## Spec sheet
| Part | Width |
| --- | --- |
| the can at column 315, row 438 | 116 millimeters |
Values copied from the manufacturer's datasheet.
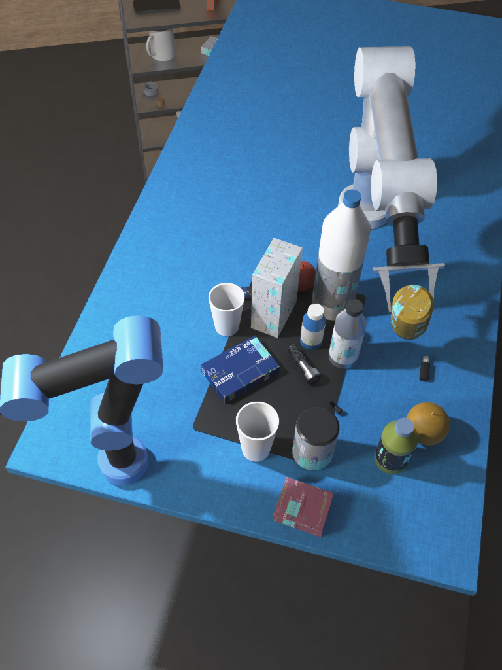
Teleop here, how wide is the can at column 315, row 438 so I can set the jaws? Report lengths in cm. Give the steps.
True span = 11.6 cm (your figure)
Answer: 11.6 cm
